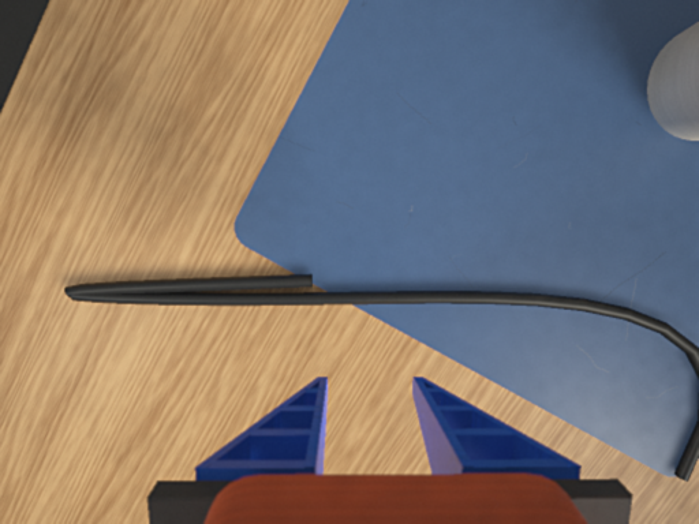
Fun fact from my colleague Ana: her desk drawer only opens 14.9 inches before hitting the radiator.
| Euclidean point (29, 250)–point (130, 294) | 2.3 inches |
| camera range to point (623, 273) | 8.8 inches |
